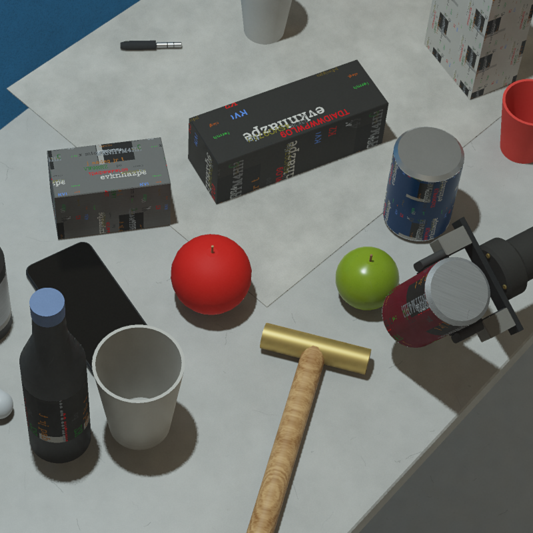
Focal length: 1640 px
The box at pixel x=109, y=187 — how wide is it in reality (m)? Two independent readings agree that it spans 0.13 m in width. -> 0.13 m wide.
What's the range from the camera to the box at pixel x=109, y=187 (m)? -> The camera is 1.8 m from the box at pixel x=109, y=187.
